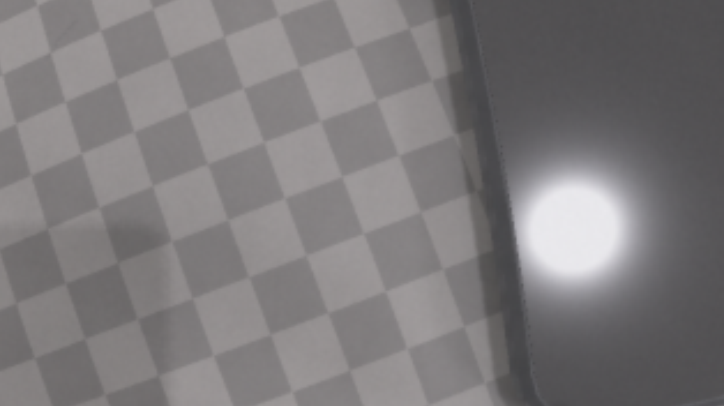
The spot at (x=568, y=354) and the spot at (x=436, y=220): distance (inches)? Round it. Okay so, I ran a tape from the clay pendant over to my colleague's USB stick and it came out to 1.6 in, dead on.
Approximately 1 in
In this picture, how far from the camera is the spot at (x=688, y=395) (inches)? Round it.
Approximately 4 in
